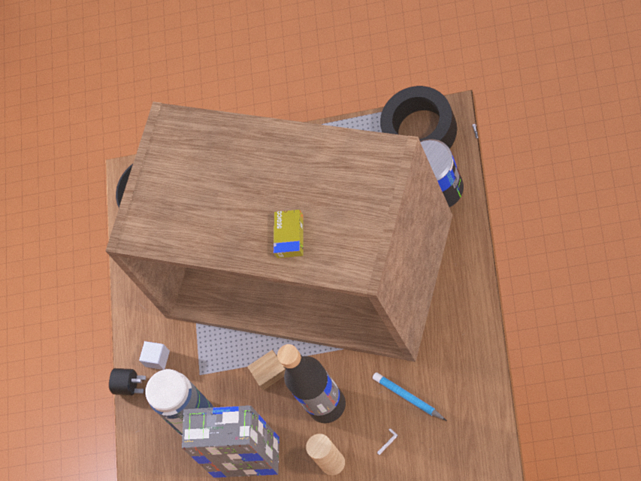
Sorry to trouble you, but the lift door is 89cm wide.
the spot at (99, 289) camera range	383cm
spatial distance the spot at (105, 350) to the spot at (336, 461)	118cm
